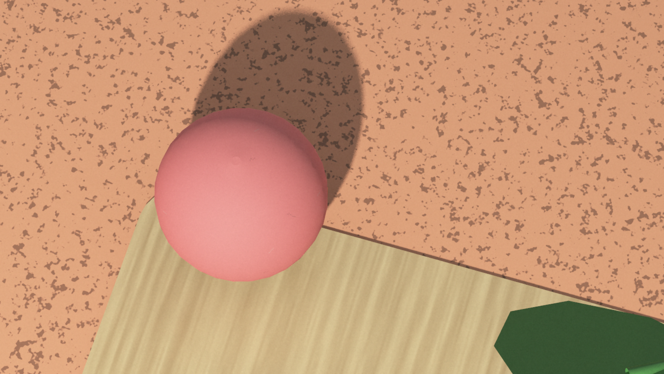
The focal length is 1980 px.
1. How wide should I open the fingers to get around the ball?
0.056 metres
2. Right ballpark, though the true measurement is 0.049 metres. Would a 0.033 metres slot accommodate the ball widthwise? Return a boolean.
False
